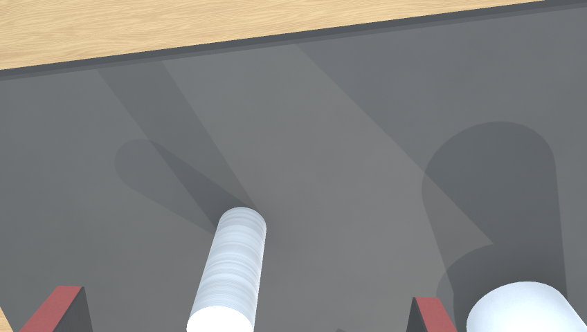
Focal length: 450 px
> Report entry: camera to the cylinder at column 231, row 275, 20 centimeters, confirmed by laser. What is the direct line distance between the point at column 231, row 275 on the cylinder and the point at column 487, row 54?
It comes to 16.1 centimeters.
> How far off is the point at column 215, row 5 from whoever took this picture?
77.8 centimeters from the camera.
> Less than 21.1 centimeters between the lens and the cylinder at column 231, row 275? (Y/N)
Y
